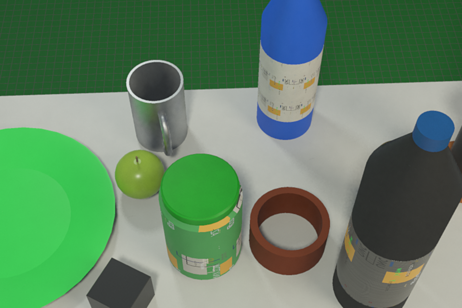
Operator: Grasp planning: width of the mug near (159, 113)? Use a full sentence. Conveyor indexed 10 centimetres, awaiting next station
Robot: The physical width of the mug near (159, 113) comes out to 6.8 centimetres.
